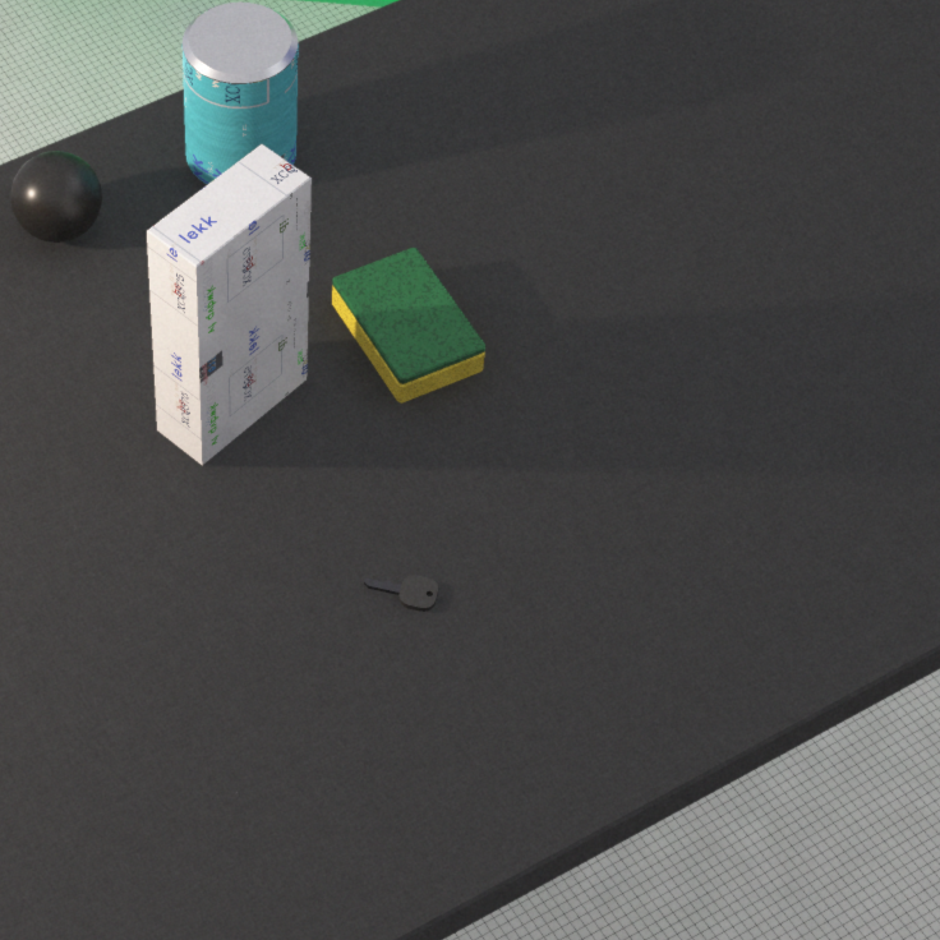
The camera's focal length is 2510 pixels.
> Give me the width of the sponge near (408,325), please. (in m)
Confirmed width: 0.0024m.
I think there's been a mix-up: it looks like 0.07m, not 0.0024m.
